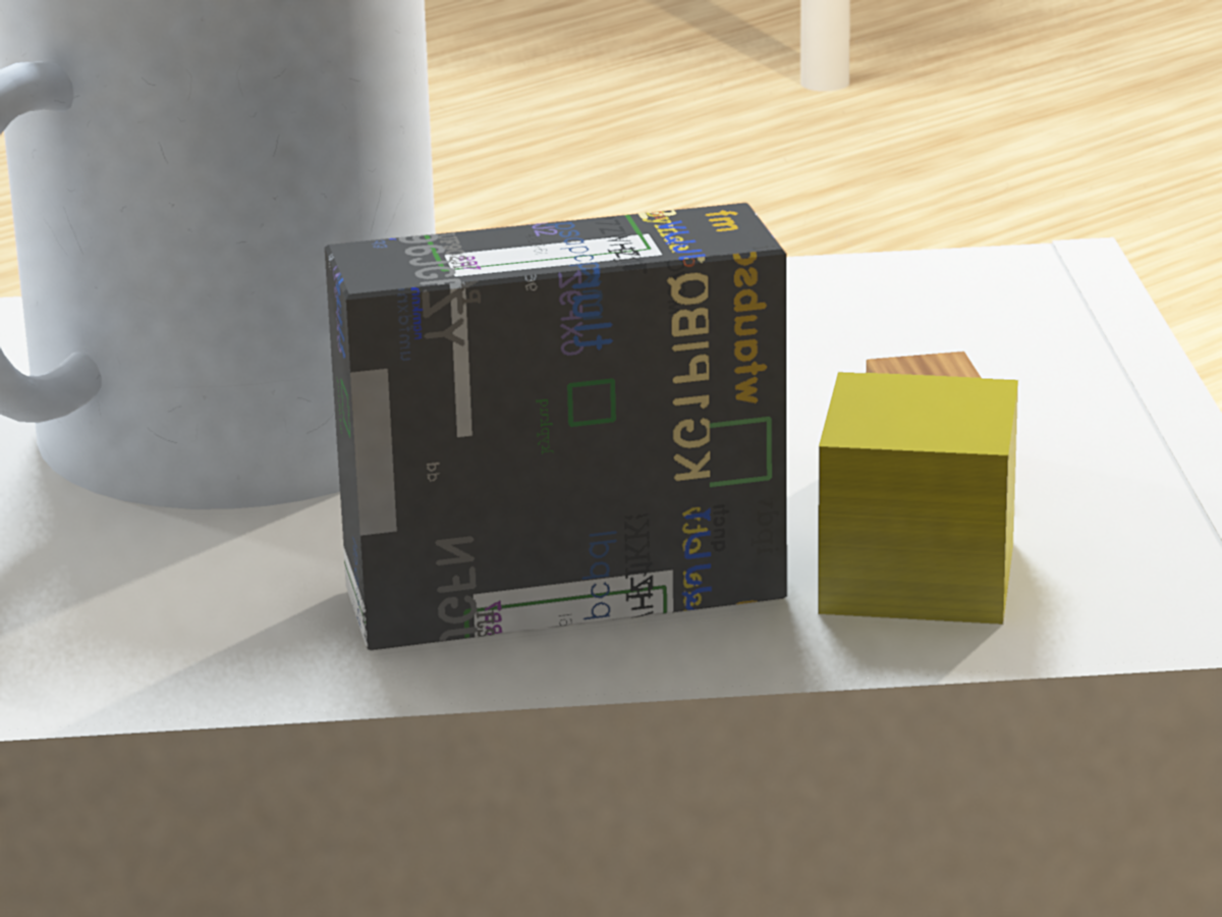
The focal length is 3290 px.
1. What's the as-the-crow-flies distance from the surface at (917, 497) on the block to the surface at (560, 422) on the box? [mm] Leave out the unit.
71
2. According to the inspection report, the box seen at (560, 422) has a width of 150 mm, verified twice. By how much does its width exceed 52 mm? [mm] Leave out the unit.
98
